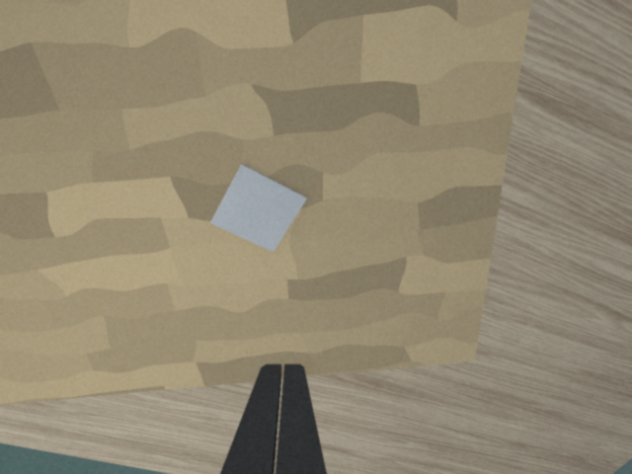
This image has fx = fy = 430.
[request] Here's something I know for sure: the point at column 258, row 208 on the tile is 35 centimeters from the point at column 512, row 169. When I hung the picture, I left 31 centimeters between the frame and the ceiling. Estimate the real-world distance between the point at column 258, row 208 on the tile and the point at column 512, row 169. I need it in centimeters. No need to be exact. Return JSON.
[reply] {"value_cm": 35}
